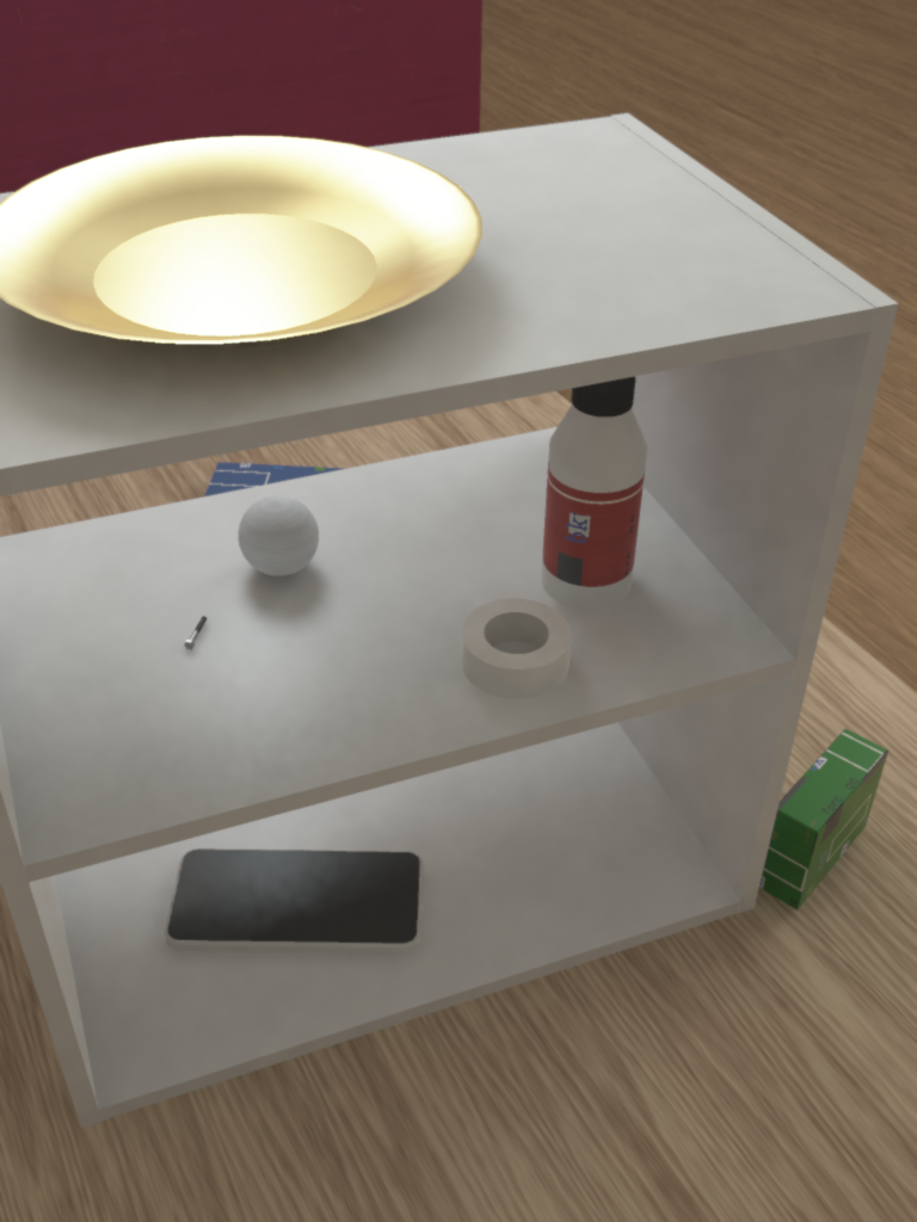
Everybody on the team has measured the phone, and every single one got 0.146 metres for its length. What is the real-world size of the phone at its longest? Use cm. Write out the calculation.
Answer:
Actual size = 14.6 cm (as stated)
No estimate is needed, so the answer is 14.6 cm.
